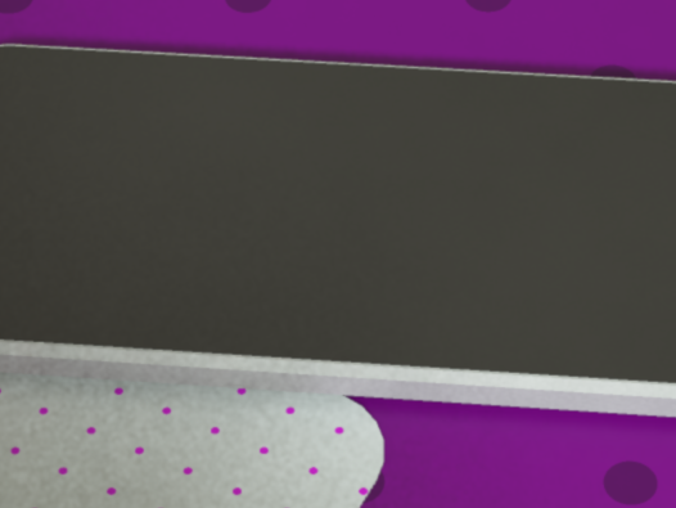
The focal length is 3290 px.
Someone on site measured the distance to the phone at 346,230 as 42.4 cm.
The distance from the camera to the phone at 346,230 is 42.4 cm.
